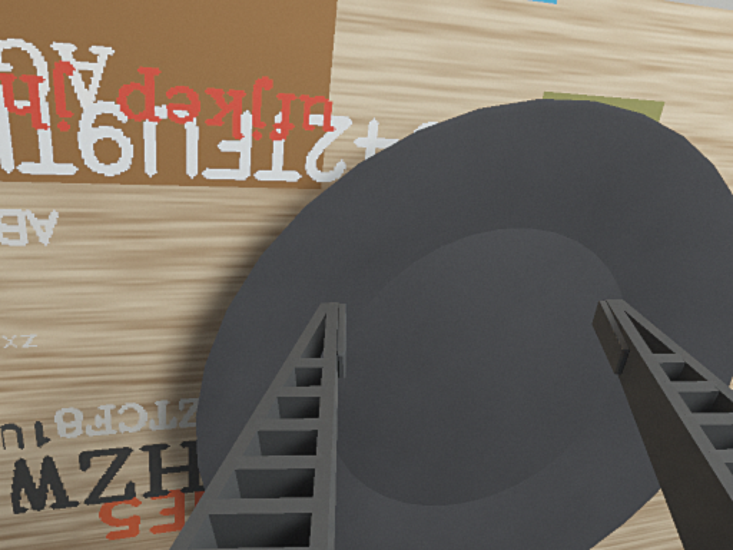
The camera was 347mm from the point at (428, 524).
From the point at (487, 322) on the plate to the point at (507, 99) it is 106mm.
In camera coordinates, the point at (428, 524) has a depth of 347mm.
